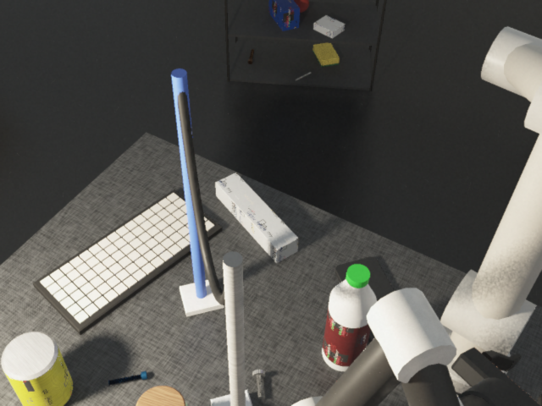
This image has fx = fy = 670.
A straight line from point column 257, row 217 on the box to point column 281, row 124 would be 118.1 cm long.
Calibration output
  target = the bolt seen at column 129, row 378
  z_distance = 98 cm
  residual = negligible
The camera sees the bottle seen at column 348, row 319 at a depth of 90 cm.
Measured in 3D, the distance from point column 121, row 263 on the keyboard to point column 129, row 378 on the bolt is 20.8 cm.
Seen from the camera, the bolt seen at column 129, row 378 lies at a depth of 98 cm.
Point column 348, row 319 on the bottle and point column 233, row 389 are 18.6 cm apart.
